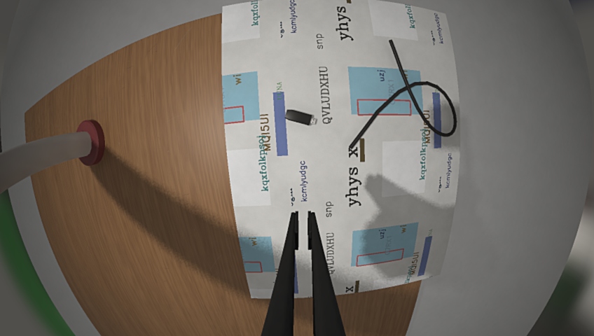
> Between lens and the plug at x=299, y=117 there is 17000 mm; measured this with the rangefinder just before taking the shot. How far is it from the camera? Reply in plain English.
I think there's been a mix-up: it looks like 295 mm, not 17000 mm.
